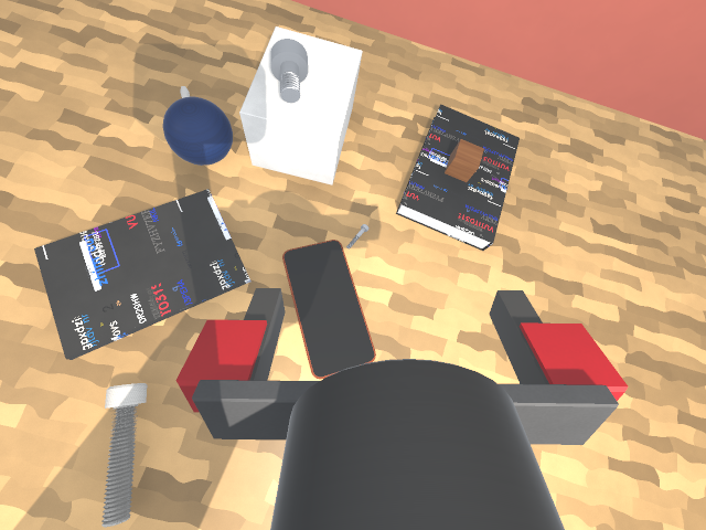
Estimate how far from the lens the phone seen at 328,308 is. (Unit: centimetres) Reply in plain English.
About 35.8 cm.
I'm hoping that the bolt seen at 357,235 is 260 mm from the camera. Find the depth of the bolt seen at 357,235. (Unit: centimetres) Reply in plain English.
It's 39.3 cm away.
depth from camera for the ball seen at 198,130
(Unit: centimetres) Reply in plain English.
It's roughly 34.4 cm from the lens.
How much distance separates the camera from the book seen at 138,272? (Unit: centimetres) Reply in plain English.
34.1 cm from the camera.
